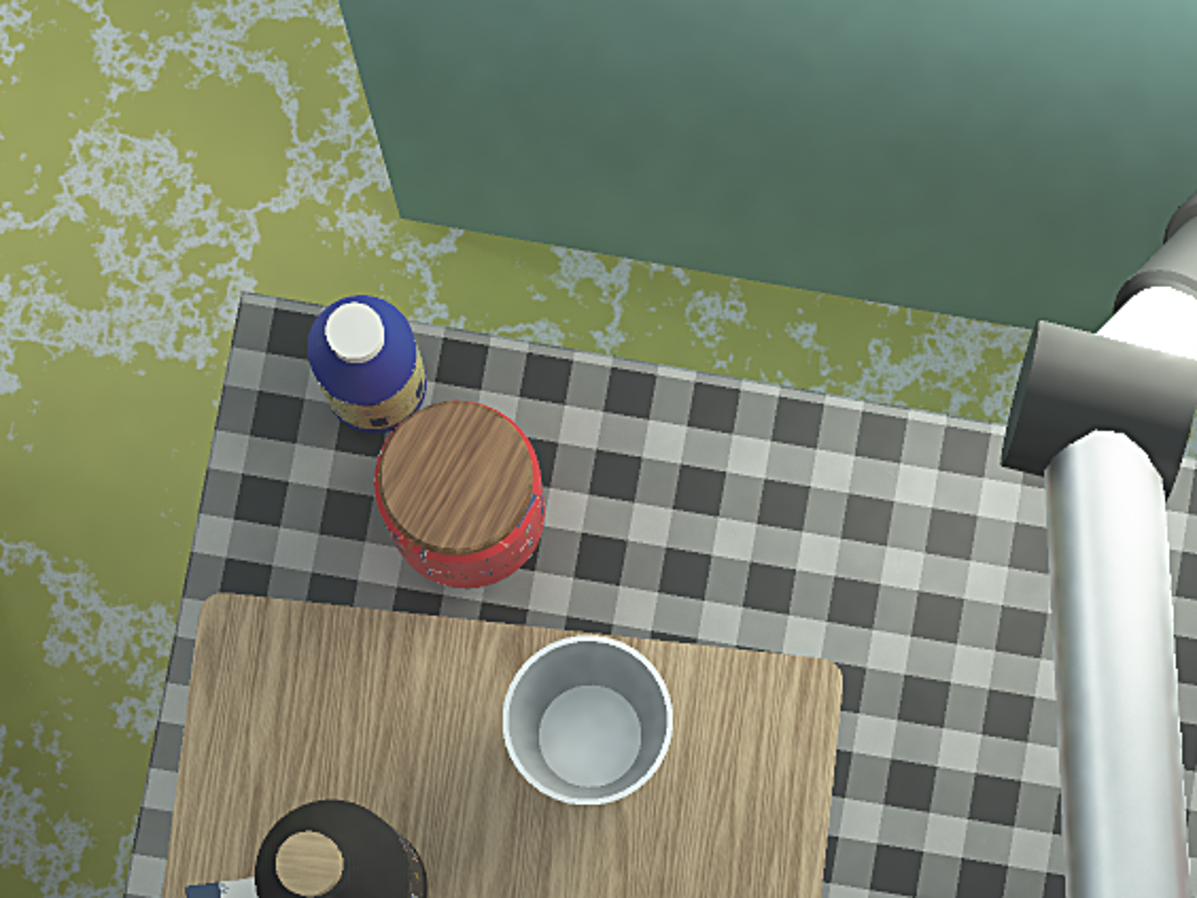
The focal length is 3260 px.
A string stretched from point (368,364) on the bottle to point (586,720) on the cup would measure 0.25 metres.
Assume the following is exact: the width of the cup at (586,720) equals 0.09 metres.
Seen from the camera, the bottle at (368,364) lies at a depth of 1.71 metres.
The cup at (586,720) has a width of 0.09 metres.
